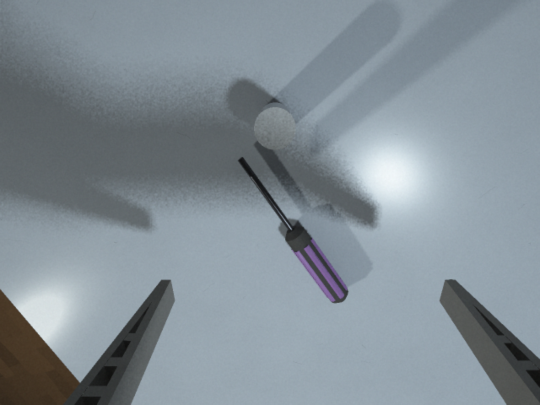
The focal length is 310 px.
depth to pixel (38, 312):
0.192 m
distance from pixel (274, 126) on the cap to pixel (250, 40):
0.046 m
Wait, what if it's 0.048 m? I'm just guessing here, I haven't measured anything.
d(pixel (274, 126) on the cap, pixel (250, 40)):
0.046 m
